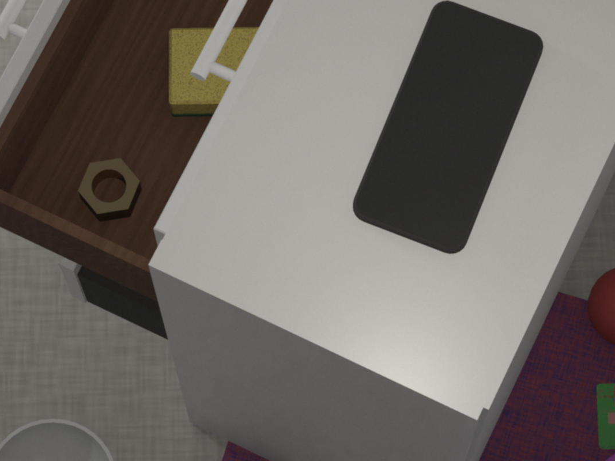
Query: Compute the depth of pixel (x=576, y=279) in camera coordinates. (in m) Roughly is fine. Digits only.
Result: 1.9
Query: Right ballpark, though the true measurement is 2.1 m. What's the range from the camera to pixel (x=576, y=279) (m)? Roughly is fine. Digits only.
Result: 2.1
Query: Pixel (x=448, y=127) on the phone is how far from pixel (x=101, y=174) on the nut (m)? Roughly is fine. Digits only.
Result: 0.4
